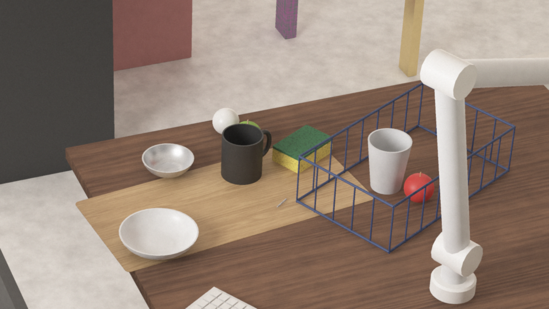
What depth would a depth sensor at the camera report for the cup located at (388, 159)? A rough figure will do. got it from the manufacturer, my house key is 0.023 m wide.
3.3 m.
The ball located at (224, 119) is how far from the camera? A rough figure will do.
3.5 m.
